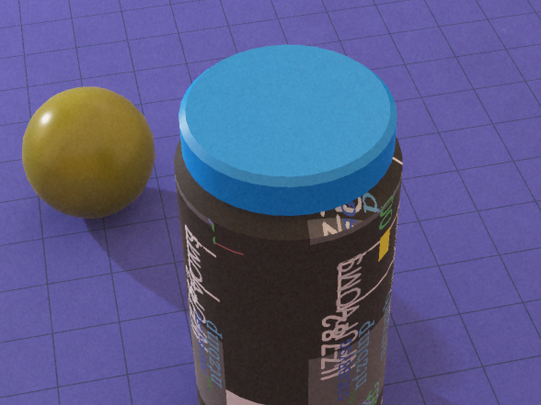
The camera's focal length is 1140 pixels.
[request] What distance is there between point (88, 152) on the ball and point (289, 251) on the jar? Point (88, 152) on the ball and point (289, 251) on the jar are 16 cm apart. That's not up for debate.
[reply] It's 16 cm.
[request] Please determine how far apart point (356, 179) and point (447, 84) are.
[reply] Straight line: 26 cm.
